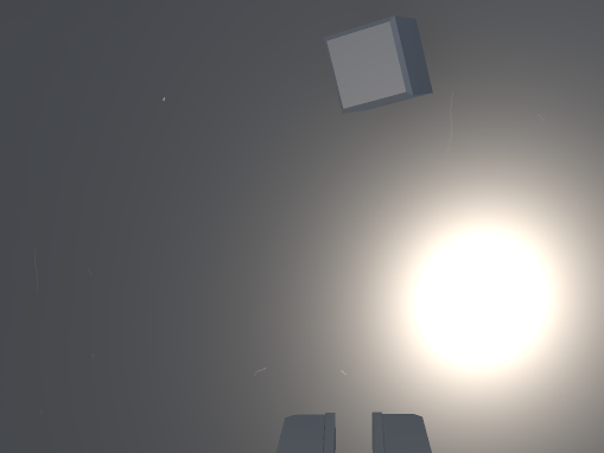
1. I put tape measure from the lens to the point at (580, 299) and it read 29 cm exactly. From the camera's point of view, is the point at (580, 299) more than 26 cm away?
yes
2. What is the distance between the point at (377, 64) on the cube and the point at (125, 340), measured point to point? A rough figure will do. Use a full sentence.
The segment joining the point at (377, 64) on the cube and the point at (125, 340) has a length of 20 cm.
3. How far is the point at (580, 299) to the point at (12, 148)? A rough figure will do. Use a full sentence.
Between the point at (580, 299) and the point at (12, 148), the distance is 28 cm.
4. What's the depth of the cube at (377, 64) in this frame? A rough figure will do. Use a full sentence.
The z-distance from the camera to the cube at (377, 64) is 28 cm.
